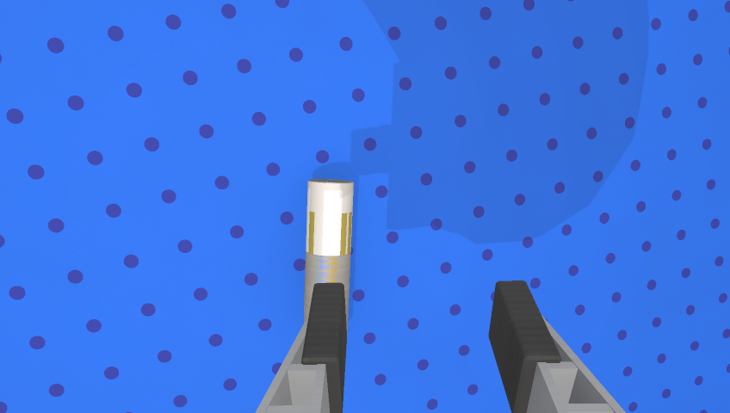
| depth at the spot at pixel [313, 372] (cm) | 8.6 |
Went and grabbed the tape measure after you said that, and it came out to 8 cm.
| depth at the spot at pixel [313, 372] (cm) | 8 |
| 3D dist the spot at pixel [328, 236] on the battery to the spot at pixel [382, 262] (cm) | 3.3 |
